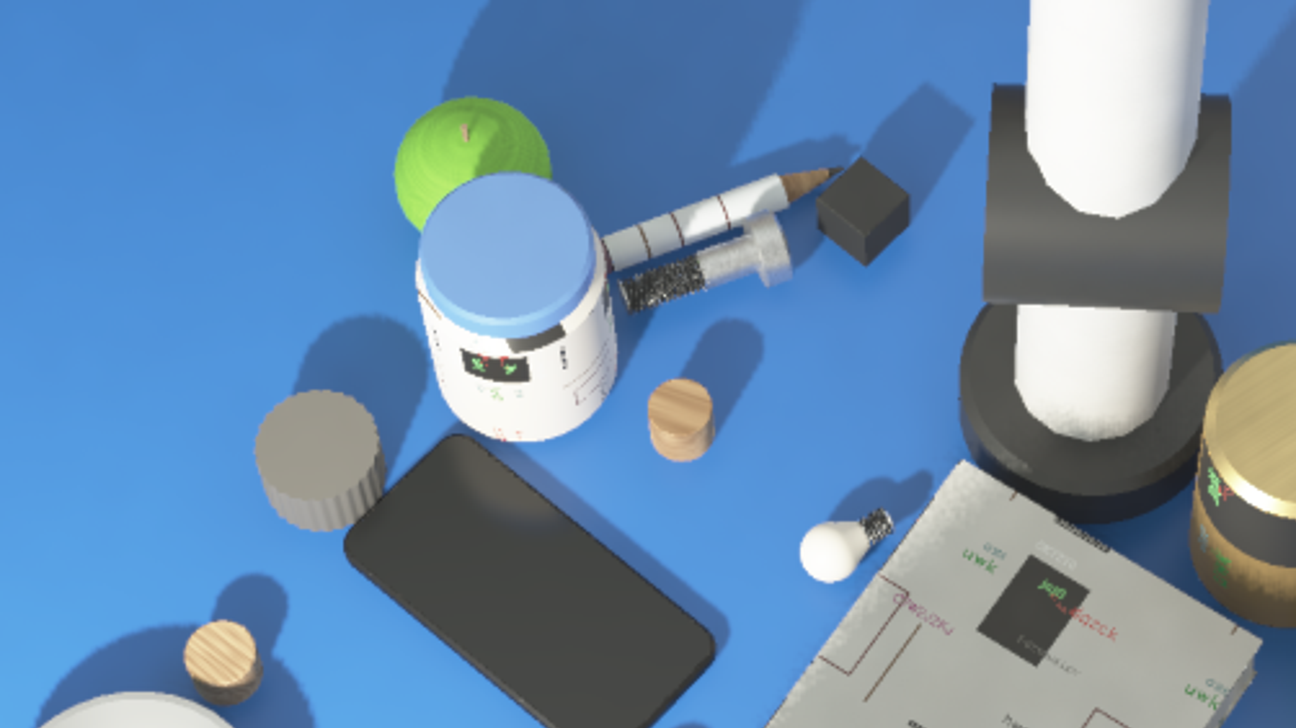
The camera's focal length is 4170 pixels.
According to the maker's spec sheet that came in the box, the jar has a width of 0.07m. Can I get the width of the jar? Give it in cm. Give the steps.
Actual size = 7.0 cm (as stated)
There's nothing to calculate: the width is 7.0 cm.
